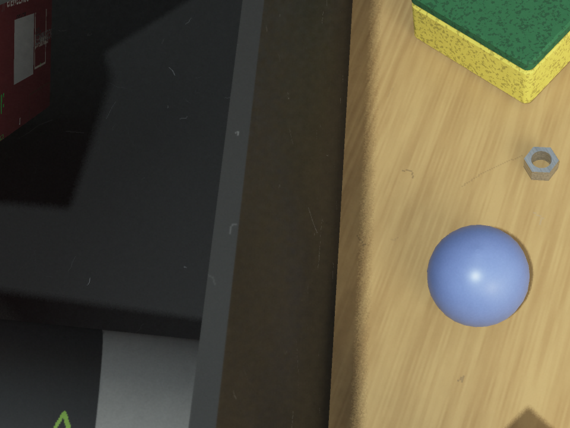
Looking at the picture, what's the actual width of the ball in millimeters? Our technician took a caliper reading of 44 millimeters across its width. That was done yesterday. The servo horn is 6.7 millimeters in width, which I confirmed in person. 44 millimeters.
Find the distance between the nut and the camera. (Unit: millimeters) 517 millimeters.
